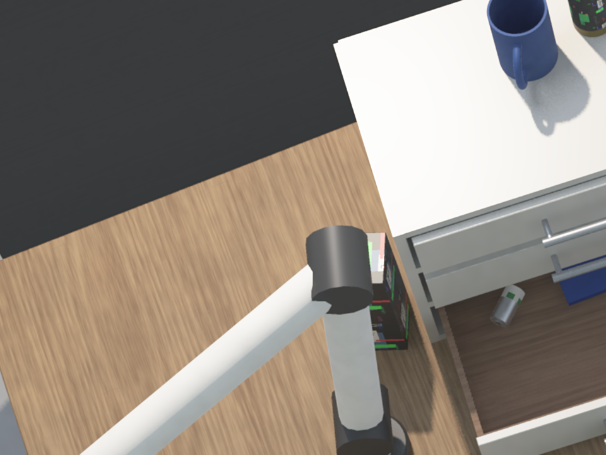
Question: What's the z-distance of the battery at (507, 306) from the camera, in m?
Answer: 4.4

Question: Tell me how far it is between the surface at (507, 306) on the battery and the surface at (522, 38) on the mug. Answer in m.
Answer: 0.4

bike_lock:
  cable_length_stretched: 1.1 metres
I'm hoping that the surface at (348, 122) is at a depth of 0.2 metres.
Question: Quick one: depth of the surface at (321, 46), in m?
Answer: 5

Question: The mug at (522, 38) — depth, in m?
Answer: 4.1

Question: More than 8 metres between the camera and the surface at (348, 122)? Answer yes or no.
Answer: no

